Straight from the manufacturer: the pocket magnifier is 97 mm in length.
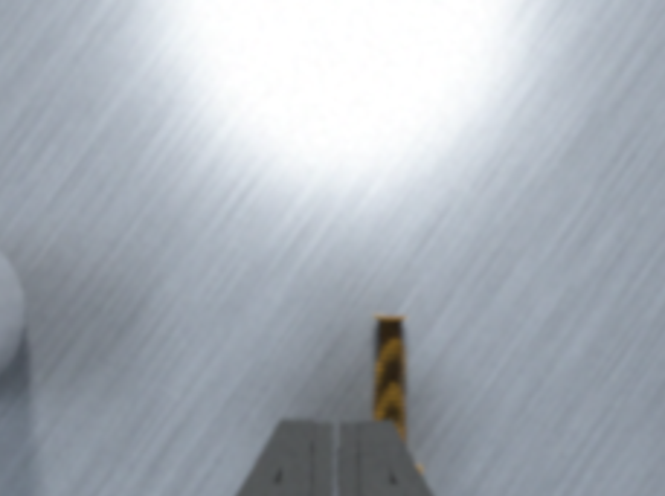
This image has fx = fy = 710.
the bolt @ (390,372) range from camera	192 mm
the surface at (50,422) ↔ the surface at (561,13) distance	191 mm
